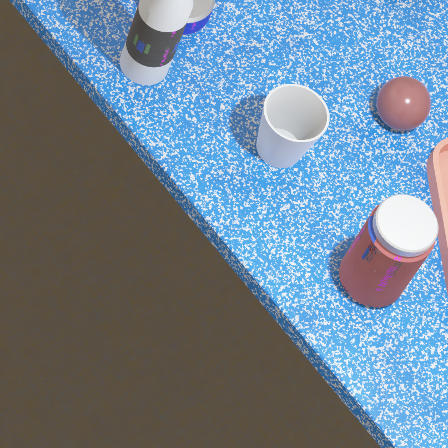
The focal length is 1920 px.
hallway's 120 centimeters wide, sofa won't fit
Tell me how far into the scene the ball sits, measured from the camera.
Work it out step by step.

Real size ≈ 6.6 cm
Opposite edges: (376, 103), (431, 103)
Size in the image = 431 - 376 = 55 px
Depth = focal length * real size / size in the image = 1920 * 6.6 / 55 = 230.4 cm
